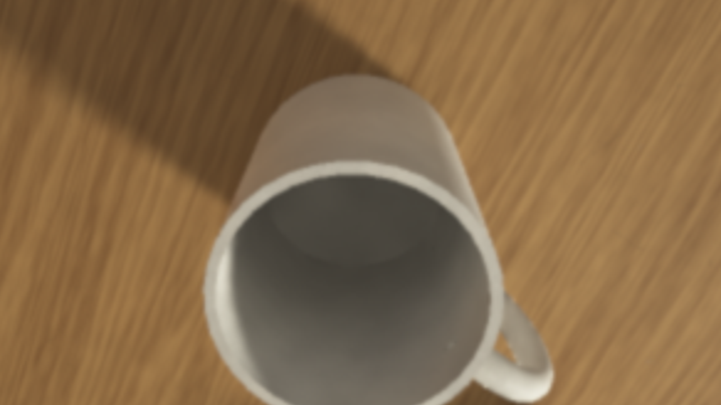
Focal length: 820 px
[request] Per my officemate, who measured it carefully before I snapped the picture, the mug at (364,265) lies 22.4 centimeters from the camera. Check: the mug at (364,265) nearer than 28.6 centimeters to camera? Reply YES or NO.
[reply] YES
